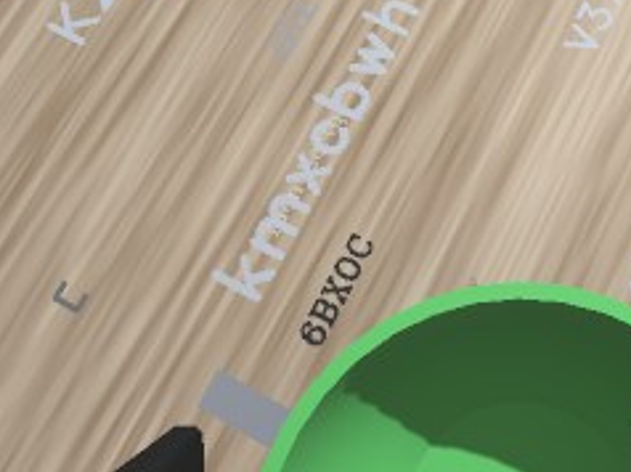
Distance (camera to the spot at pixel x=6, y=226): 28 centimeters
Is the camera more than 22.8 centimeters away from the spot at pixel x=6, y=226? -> Yes
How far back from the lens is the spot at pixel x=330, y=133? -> 25.8 centimeters
